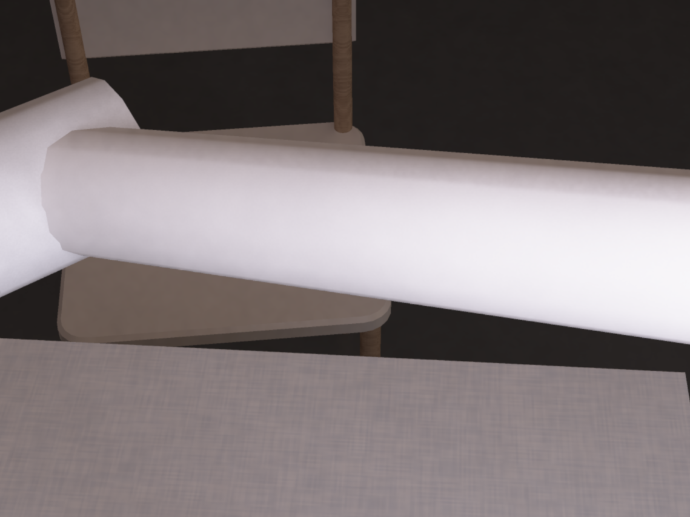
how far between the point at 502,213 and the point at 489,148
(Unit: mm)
2186mm
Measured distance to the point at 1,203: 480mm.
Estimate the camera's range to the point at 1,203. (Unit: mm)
480mm
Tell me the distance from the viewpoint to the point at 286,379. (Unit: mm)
1082mm
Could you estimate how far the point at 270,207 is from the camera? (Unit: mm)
431mm
